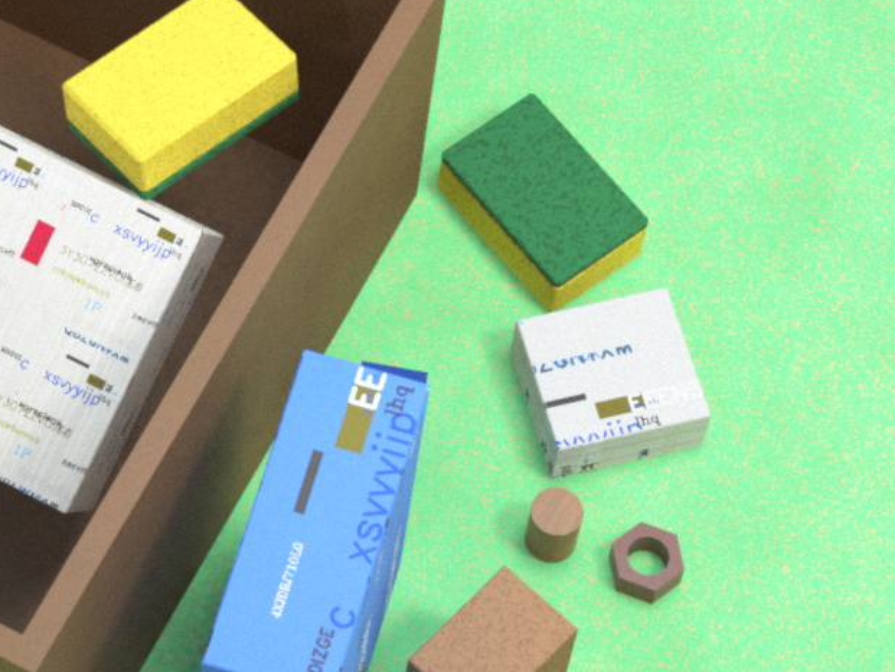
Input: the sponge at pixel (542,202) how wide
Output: 0.2ft
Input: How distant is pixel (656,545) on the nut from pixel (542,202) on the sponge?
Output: 0.6ft
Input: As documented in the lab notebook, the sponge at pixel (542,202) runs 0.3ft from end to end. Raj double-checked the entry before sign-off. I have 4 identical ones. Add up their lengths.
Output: 1.2ft
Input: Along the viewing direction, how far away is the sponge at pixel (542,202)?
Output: 6.7ft
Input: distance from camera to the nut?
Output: 6.5ft
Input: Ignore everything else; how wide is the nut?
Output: 0.1ft
